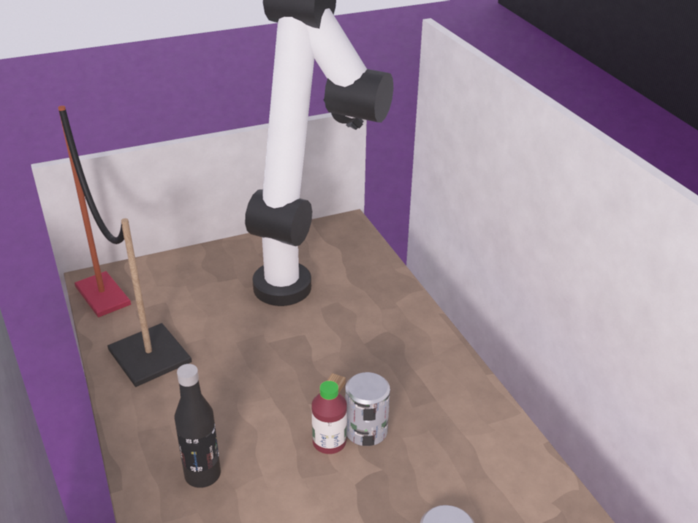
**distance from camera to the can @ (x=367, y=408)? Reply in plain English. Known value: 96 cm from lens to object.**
96 cm.

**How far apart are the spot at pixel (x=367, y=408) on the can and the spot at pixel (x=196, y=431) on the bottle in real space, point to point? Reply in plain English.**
It comes to 20.8 cm.

